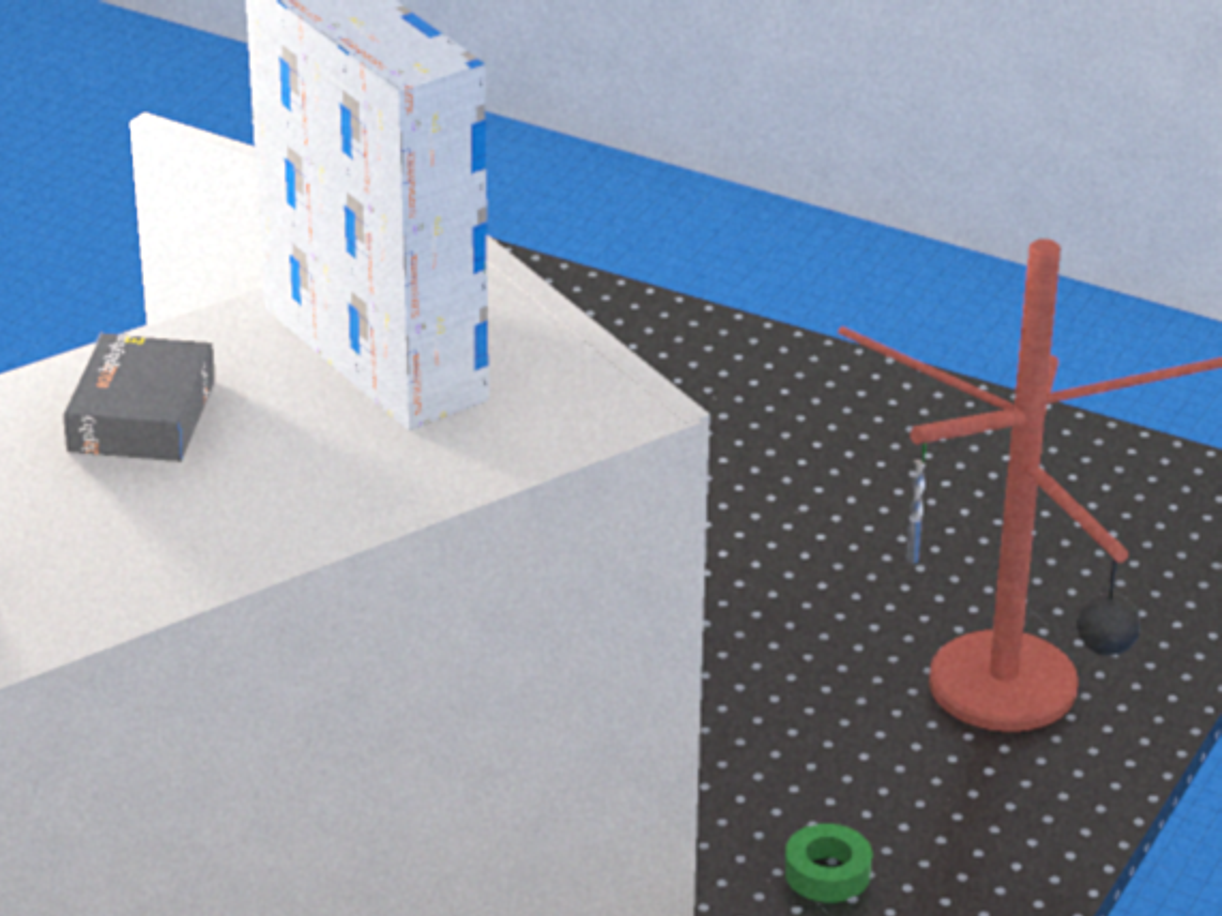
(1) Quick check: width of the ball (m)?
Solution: I'd put it at 0.04 m.
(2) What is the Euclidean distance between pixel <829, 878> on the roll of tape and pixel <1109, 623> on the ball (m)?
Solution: I get 0.25 m.
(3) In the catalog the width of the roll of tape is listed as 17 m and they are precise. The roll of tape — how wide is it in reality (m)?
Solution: Roughly 0.06 m. The 17 m figure must have the wrong number or unit.
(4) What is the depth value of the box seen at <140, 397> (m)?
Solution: 1.98 m, roughly.
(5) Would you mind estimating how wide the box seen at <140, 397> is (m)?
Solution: Looks like 0.07 m.
